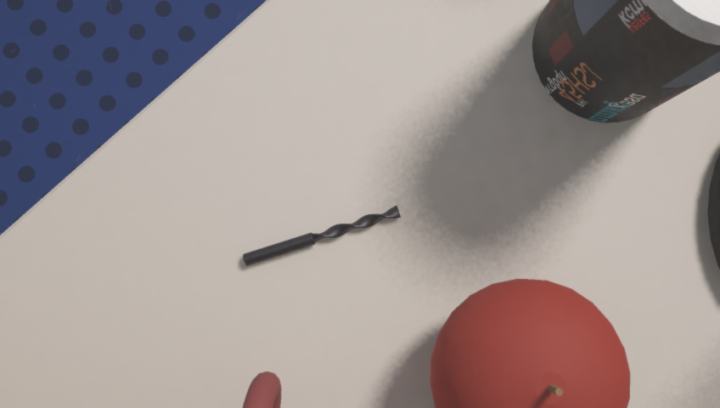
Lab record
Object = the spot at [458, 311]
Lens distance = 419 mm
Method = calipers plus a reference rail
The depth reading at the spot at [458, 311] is 419 mm.
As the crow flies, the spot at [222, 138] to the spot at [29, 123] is 1319 mm.
